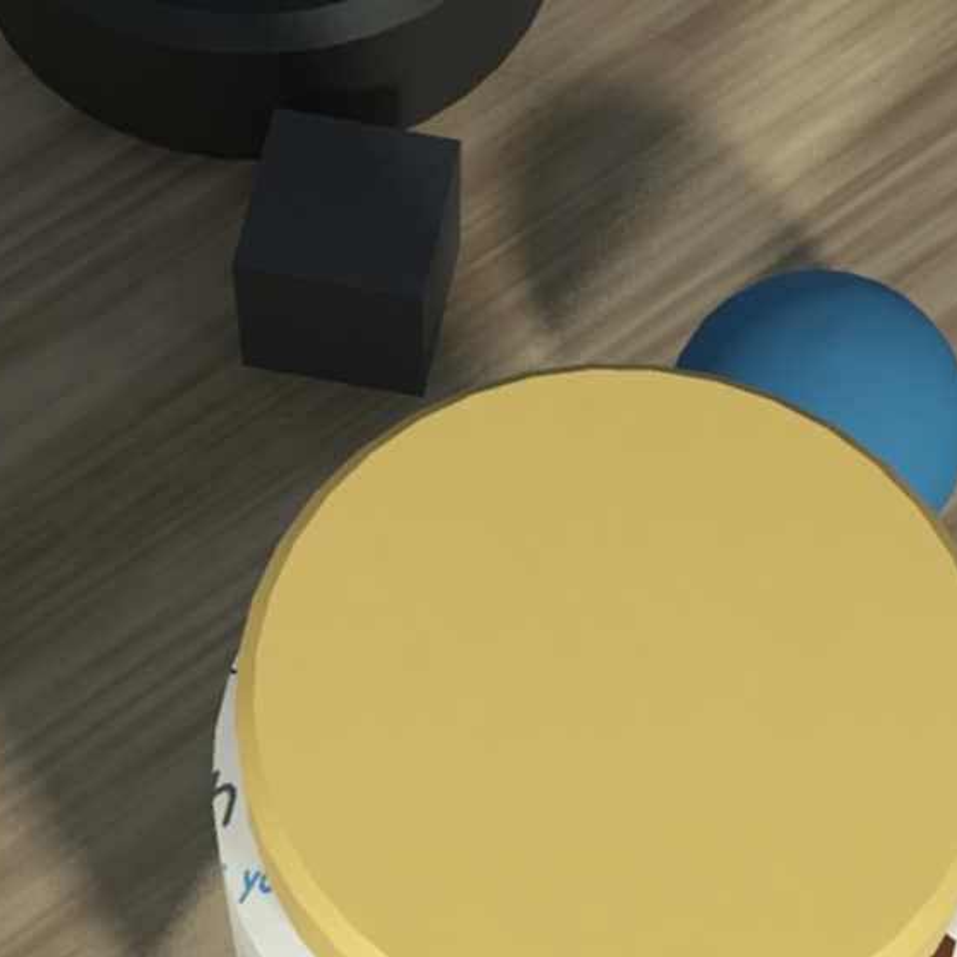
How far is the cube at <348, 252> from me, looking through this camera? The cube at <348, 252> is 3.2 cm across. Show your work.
Physical size ~ 3.2 cm, as given
Endpoints: (241, 233), (453, 270)
Size in pixels = sqrt((453 - 241)**2 + (270 - 233)**2) = 215 px
Focal length ~ 3200 px
Depth = focal length * physical size / size in pixels = 3200 * 3.2 / 215 = 47.6 cm
